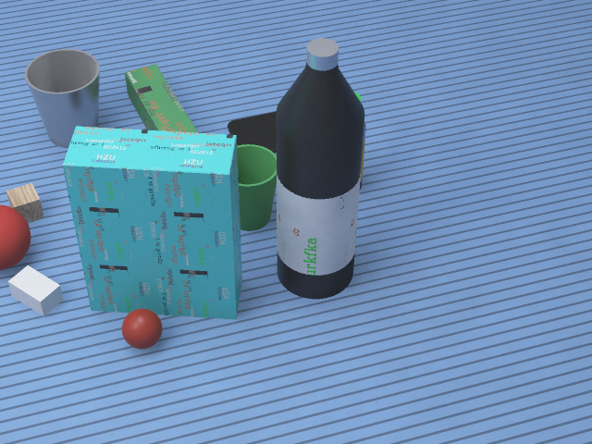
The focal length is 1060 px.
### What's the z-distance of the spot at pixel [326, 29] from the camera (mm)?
1550

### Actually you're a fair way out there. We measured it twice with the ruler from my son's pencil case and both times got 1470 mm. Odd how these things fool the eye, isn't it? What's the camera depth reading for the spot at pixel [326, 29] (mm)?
1470

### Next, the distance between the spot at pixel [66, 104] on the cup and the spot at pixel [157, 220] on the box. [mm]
295

